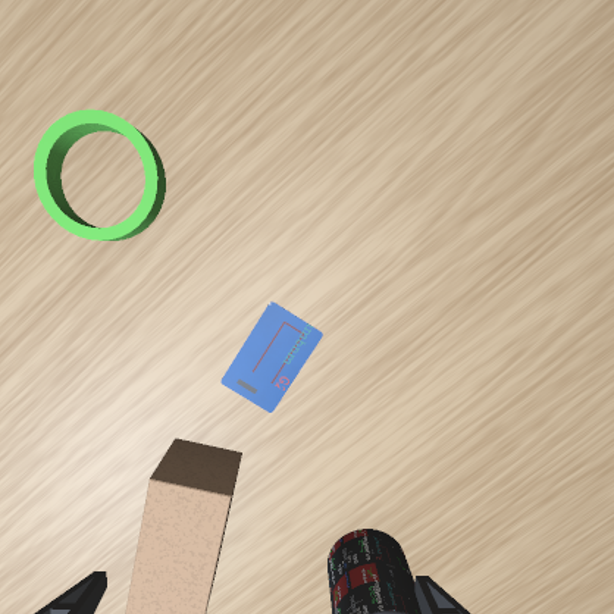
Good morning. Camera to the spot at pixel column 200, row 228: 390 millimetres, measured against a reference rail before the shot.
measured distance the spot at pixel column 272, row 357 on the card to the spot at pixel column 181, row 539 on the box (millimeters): 161
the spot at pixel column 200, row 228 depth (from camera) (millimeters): 390
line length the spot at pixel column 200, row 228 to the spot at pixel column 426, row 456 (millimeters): 282
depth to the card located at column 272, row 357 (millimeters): 403
